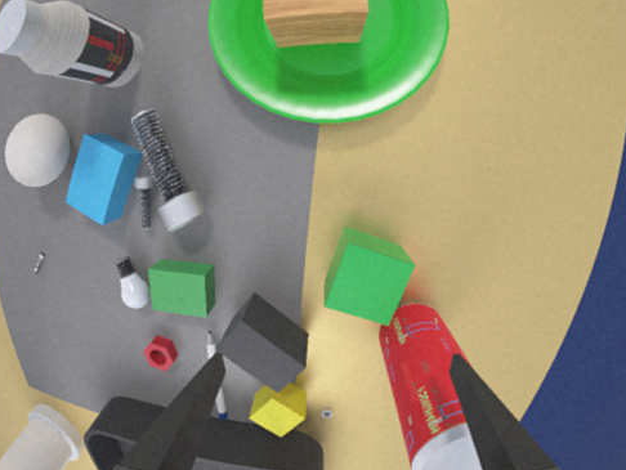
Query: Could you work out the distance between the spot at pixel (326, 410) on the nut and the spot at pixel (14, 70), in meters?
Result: ~0.439 meters
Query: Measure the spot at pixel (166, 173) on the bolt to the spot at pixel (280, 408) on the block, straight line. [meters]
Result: ~0.192 meters
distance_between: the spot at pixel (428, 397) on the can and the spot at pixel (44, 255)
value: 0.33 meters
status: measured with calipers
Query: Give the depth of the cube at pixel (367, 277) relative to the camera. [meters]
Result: ~0.195 meters
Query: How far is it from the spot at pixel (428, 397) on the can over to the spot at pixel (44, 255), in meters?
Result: 0.33 meters
